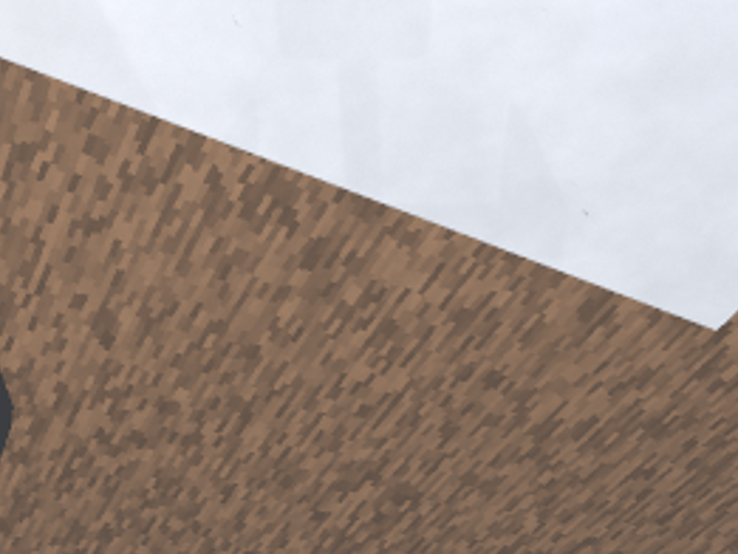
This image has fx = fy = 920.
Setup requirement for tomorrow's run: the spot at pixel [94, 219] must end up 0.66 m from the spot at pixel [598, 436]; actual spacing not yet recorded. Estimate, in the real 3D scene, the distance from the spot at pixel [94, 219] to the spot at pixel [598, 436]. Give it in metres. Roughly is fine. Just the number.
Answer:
0.98
